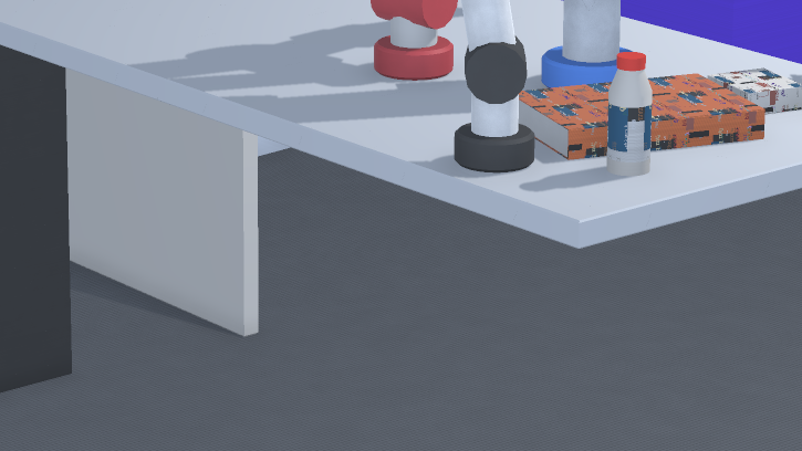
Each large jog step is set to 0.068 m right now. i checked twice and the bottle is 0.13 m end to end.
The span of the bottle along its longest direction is 0.13 m.
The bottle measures 0.04 m across.
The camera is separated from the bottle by 3.16 m.
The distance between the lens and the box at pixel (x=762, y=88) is 3.41 m.
